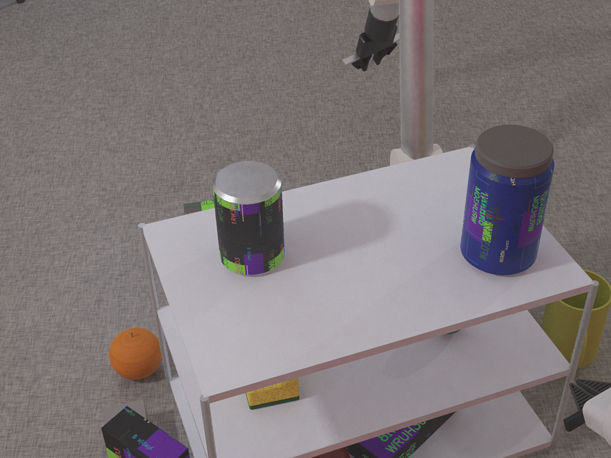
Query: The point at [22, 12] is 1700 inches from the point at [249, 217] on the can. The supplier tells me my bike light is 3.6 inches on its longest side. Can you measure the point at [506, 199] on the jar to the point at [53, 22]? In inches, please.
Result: 58.6 inches
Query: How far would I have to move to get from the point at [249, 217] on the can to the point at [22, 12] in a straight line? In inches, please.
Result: About 56.4 inches, going by the photo. Is 1700 inches a typo?
